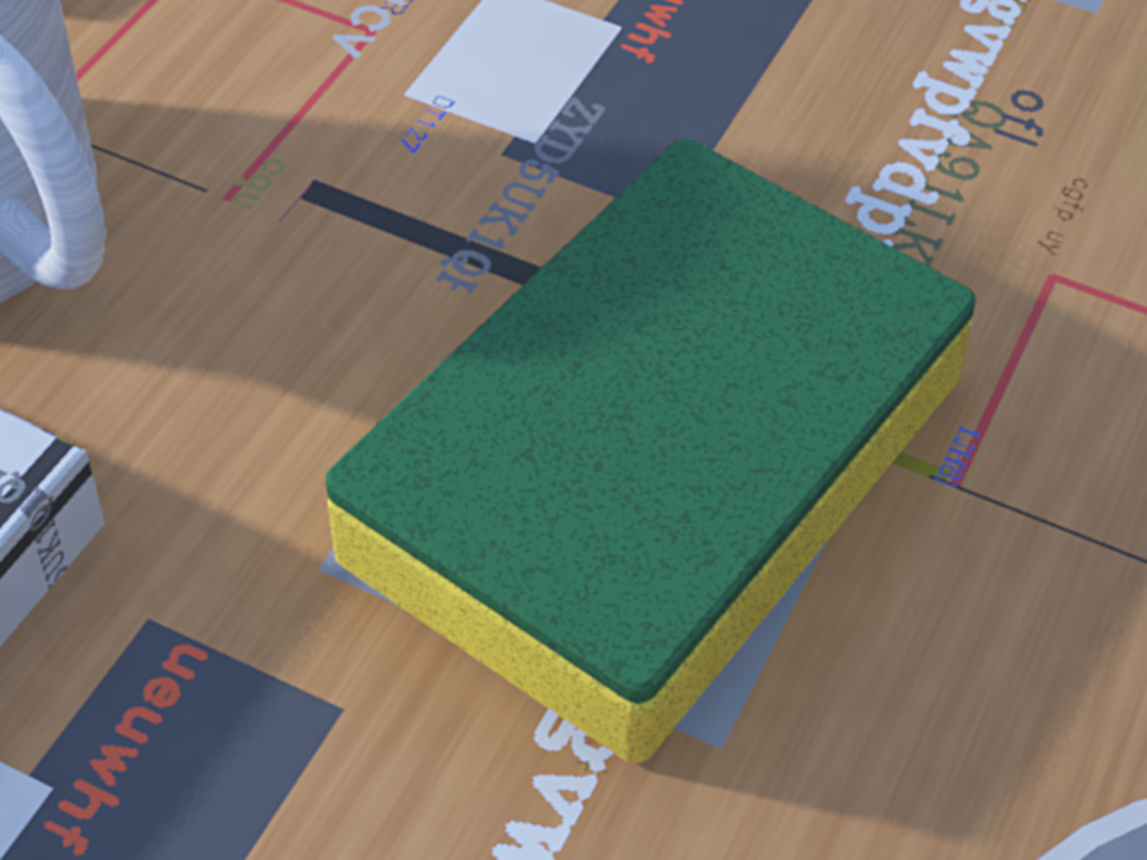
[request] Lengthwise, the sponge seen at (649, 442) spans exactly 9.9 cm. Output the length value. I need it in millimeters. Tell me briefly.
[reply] From what you told me, 99 mm.
